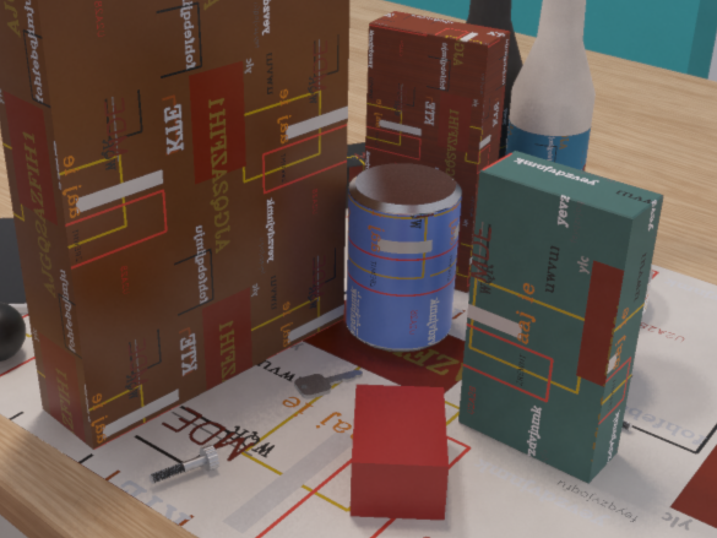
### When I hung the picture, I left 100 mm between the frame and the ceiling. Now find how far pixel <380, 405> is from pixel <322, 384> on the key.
~83 mm

